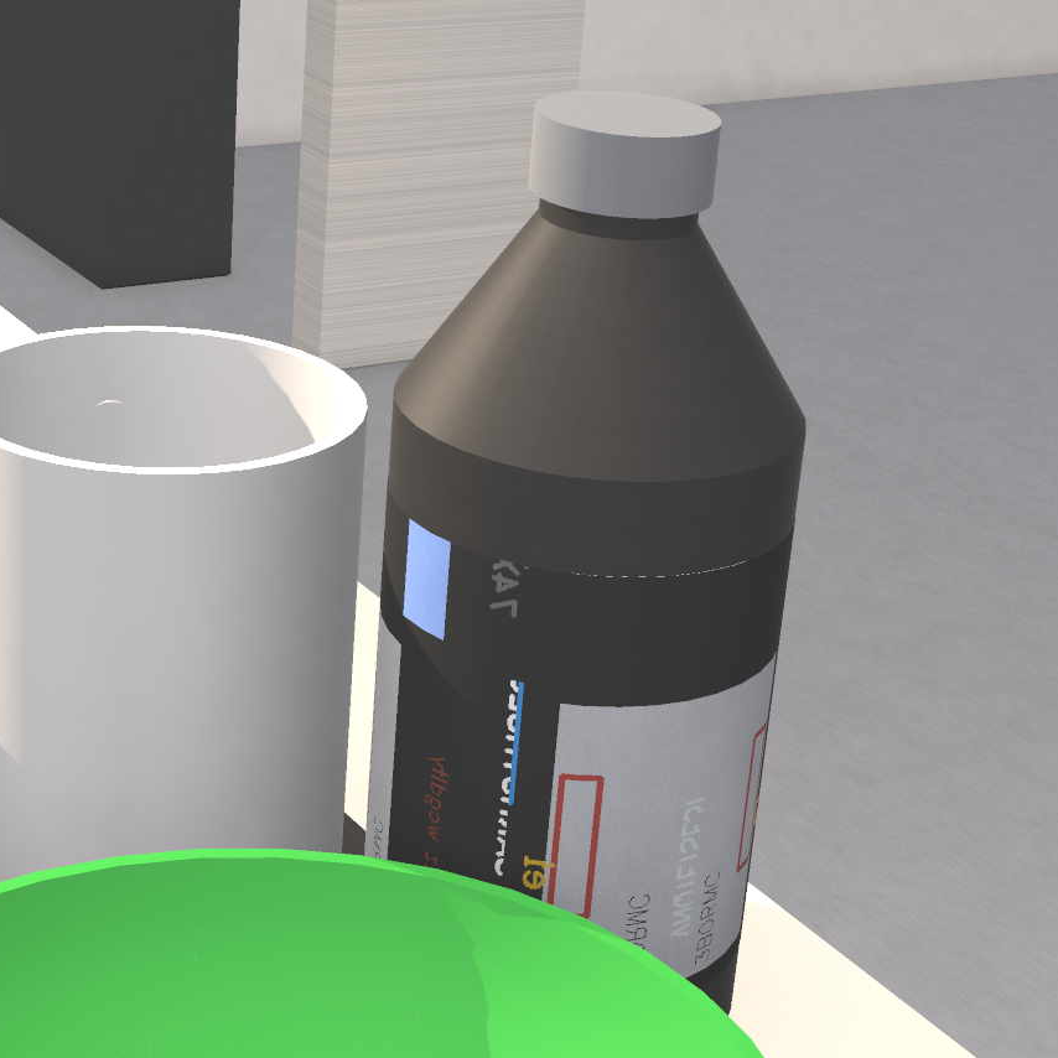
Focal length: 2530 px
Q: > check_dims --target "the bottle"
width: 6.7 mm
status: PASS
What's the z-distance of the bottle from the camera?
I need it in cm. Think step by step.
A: 6.7 mm can't be right, so I'll go by the picture.
True size ≈ 6.7 cm
Edge pixels: (385, 516), (788, 567)
Size in pixels = √((788 − 385)² + (567 − 516)²) = 406 px
Depth = focal length × true size ÷ size in pixels = 2530 × 6.7 ÷ 406 = 41.8 cm
